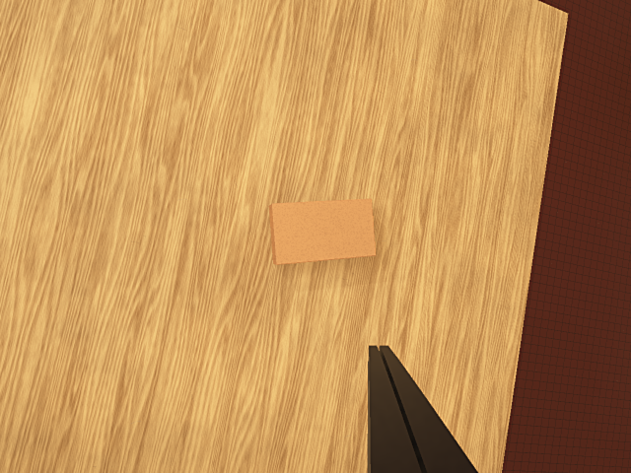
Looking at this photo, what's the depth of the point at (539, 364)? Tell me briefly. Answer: Somewhere near 141.3 centimetres.
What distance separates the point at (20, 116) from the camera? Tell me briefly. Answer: Approximately 27.8 centimetres.
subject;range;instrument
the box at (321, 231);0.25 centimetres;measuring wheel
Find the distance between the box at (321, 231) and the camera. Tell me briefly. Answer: Roughly 31.2 centimetres. The 0.25 centimetres figure must have the wrong number or unit.
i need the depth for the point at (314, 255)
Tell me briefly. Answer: 31 centimetres from the camera.
